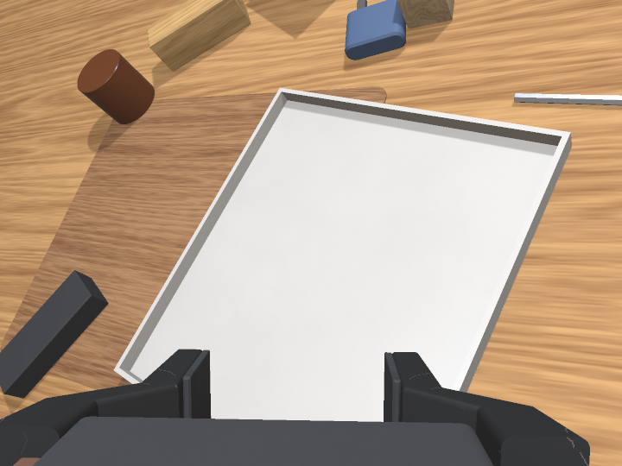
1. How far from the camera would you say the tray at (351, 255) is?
Roughly 30.2 cm
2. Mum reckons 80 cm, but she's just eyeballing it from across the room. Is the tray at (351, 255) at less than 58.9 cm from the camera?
Yes
